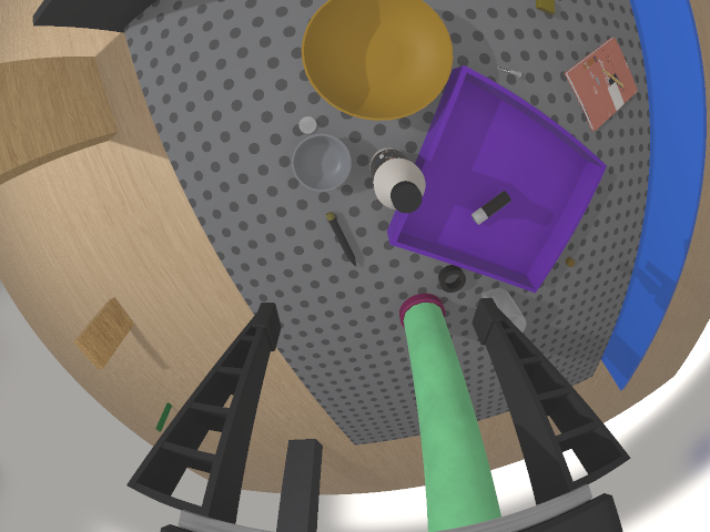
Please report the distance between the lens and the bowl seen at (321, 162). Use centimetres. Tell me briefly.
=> About 39.4 cm.
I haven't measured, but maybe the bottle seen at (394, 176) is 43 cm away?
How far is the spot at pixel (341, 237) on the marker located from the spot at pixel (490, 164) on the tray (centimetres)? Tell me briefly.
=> About 26.8 cm.
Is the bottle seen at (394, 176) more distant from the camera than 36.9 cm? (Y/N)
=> N
